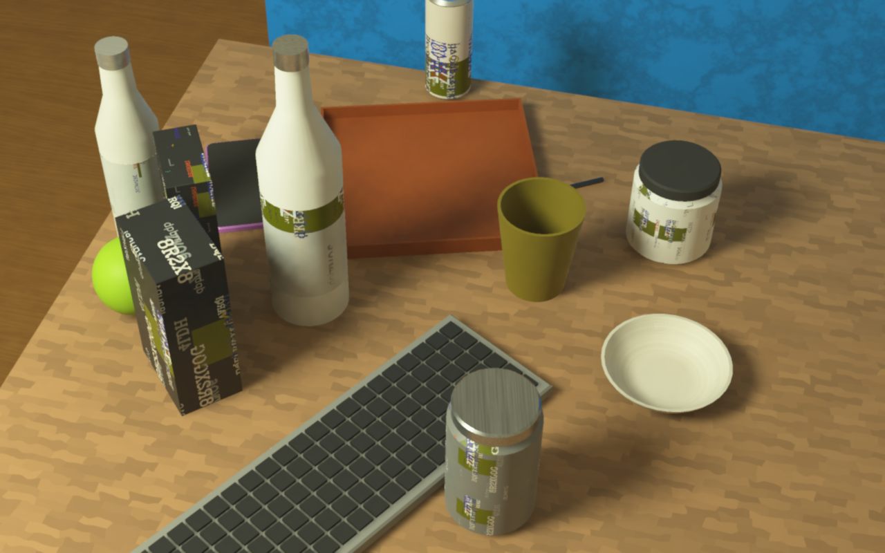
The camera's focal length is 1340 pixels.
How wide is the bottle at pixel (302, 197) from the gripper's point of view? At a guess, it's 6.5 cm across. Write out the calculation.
Distance from the camera ≈ 119.4 cm
Opposite edges: (259, 183), (342, 177)
Span in the image = sqrt((342 - 259)^2 + (183 - 177)^2) = 83 px
Real span = distance from the camera * span in the image / focal length = 119.4 * 83 / 1340 = 7.4 cm
